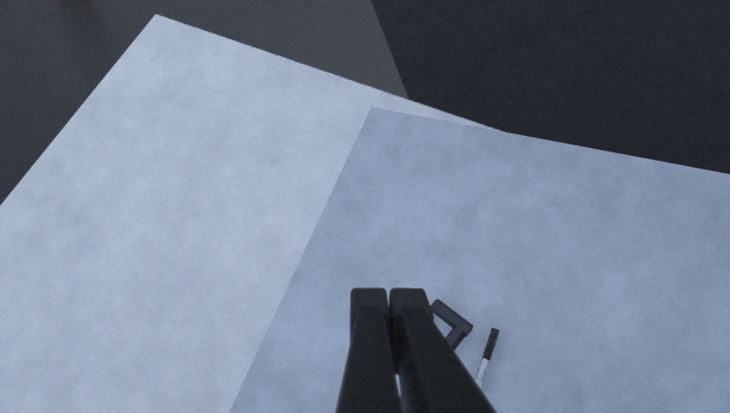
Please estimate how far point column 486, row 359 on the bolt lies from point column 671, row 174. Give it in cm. It's about 17.6 centimeters.
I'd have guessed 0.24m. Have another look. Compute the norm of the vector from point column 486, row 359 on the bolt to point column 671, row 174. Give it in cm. About 17.6 centimeters apart.
